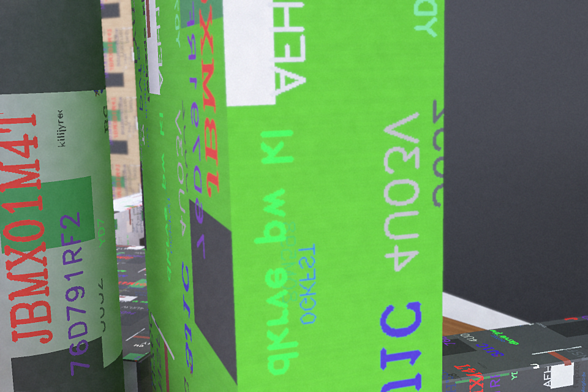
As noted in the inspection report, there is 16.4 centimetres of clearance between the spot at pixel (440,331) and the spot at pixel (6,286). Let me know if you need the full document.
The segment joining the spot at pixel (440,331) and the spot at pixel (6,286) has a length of 16.4 centimetres.
